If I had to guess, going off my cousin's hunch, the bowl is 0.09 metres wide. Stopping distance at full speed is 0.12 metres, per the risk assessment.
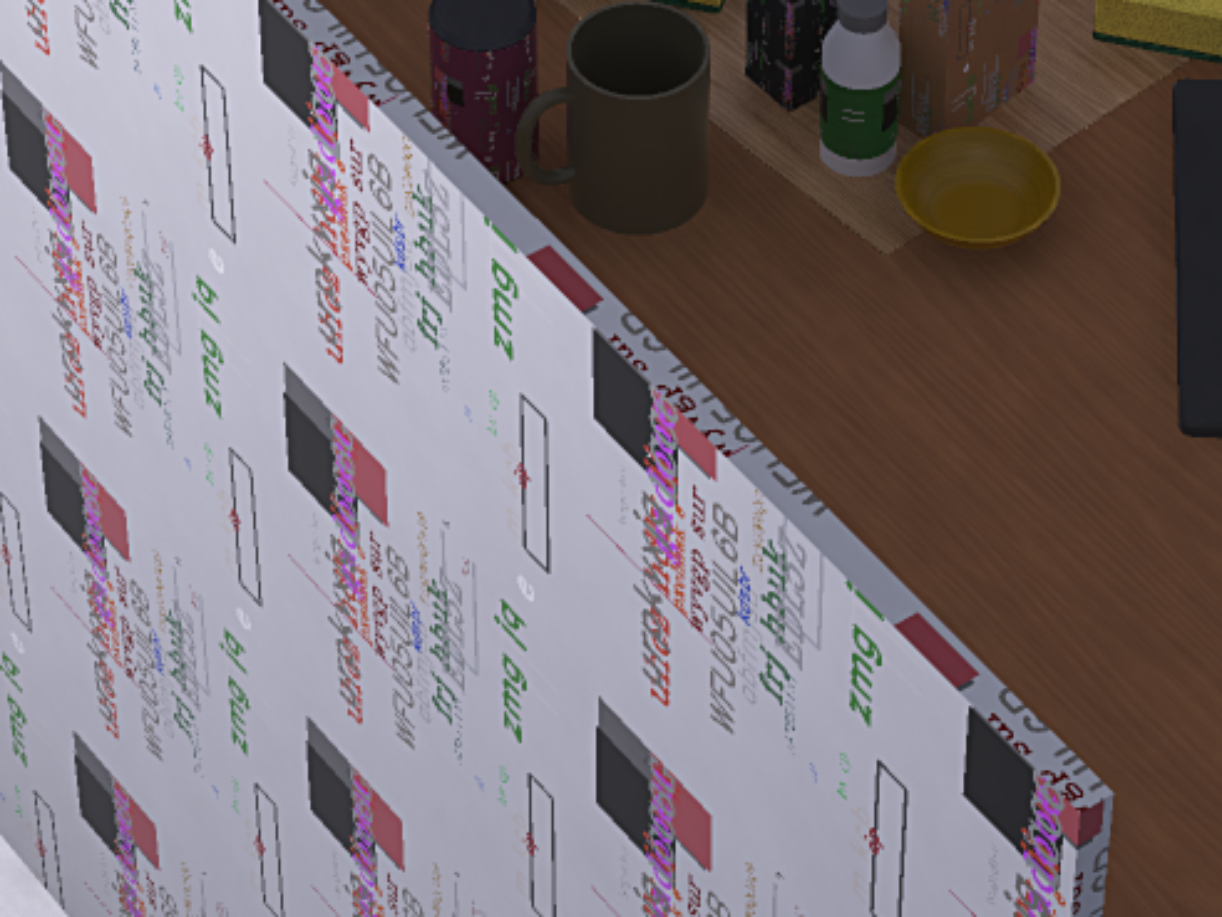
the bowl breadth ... 0.1 metres
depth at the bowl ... 3.57 metres
